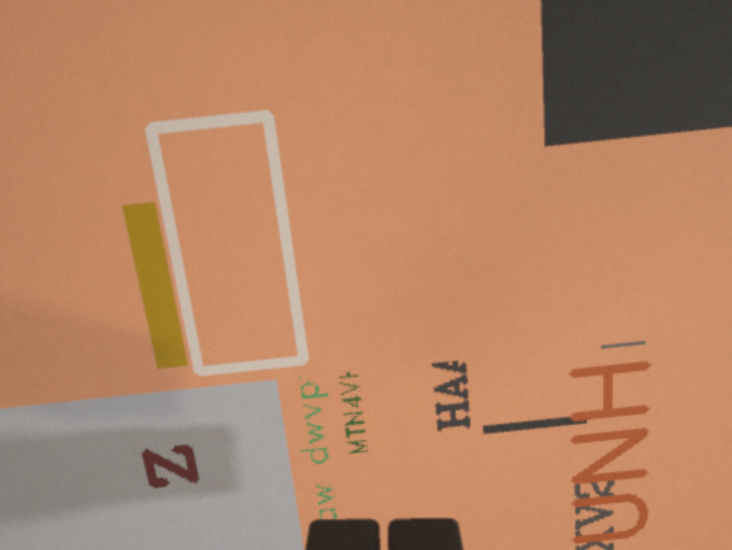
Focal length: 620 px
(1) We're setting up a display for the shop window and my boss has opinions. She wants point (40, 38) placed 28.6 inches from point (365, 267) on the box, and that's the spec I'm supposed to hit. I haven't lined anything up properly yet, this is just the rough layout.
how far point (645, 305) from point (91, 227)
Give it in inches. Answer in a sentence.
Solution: That's roughly 3.5 inches.
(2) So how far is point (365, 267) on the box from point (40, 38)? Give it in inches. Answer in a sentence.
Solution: I'd say 2.2 inches.
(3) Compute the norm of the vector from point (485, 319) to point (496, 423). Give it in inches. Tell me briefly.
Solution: 0.7 inches or so.
